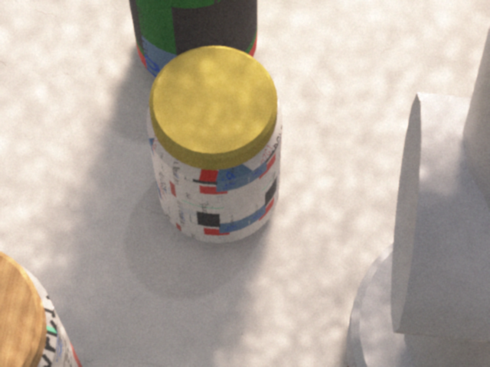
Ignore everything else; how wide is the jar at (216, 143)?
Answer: 61 millimeters
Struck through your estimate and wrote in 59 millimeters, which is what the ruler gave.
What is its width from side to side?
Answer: 59 millimeters
